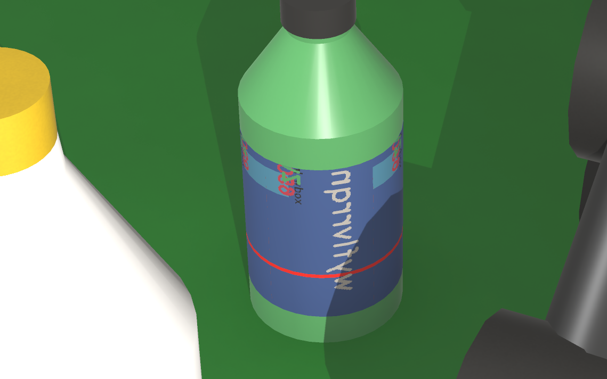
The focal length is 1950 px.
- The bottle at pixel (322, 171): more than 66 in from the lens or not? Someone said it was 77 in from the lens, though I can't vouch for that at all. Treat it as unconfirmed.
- nope
